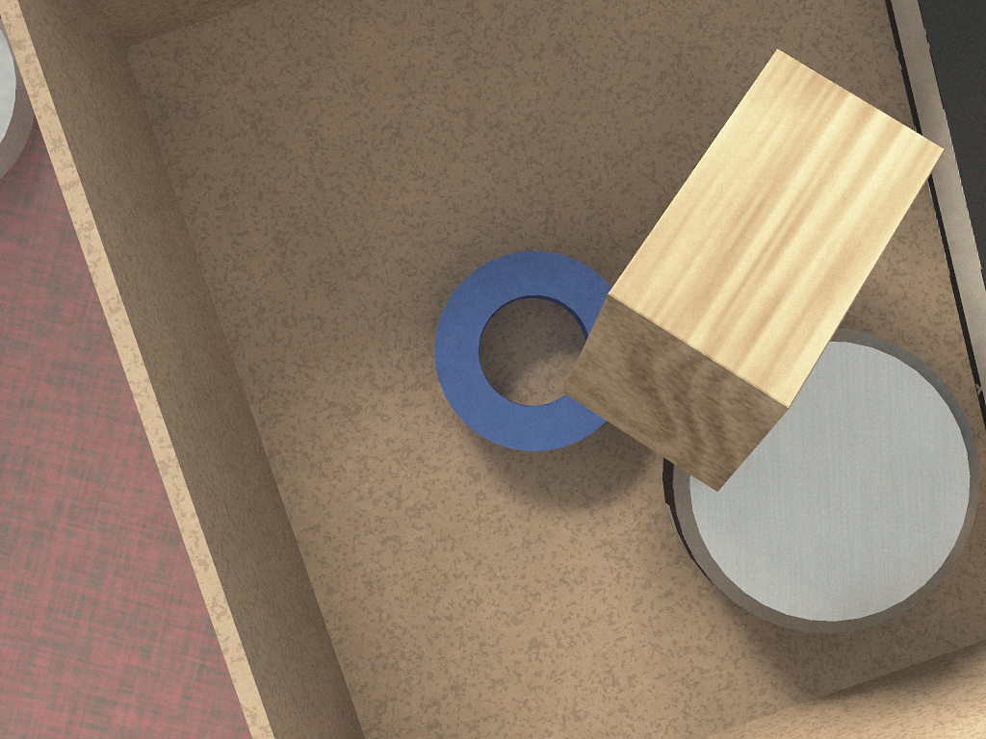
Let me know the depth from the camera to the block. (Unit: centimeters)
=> 34.9
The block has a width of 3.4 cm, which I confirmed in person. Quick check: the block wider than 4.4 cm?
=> no
